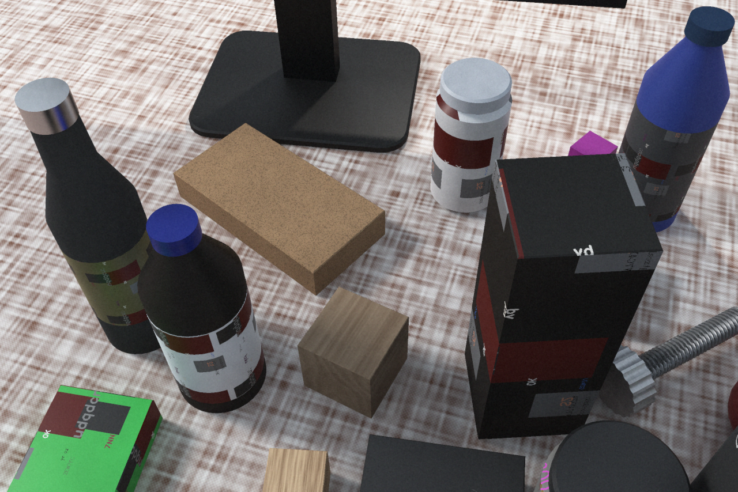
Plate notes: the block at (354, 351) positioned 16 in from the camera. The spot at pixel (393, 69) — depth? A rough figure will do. Around 24 in.
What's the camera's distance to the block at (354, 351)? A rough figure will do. 16 in.
